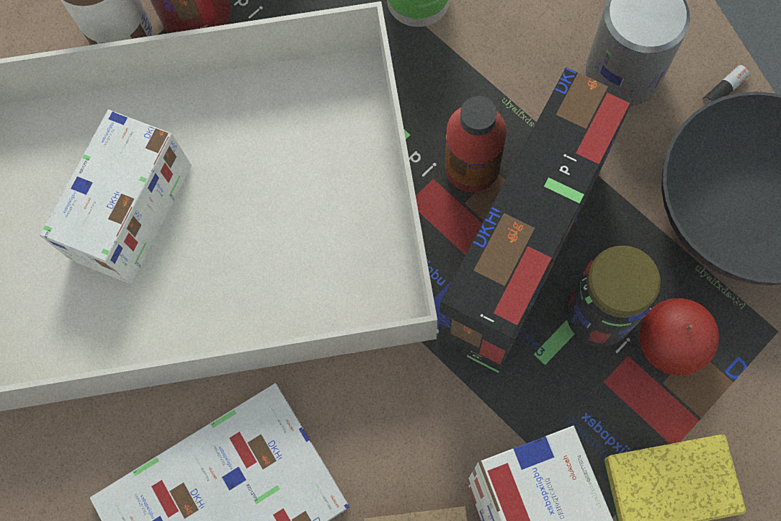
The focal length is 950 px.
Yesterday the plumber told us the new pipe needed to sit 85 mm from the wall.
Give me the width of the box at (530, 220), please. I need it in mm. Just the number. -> 61
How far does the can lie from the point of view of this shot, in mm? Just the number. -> 812
